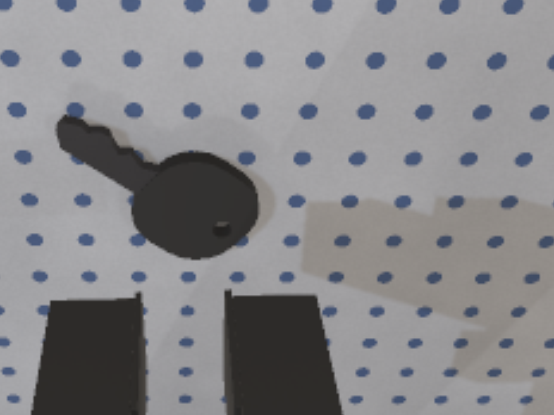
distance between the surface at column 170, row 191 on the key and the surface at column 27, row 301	0.047 m.
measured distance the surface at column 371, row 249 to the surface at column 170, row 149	0.05 m.
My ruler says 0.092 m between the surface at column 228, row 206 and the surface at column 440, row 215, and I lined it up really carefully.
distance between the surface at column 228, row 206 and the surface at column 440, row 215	0.092 m.
